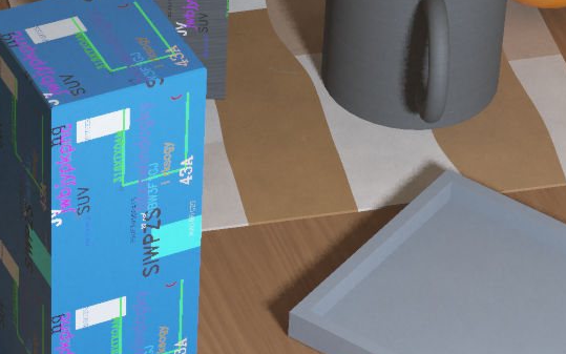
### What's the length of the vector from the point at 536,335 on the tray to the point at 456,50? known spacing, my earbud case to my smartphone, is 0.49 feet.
0.5 feet

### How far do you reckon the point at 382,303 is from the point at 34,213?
0.8 feet

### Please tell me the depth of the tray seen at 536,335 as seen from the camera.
4.9 feet

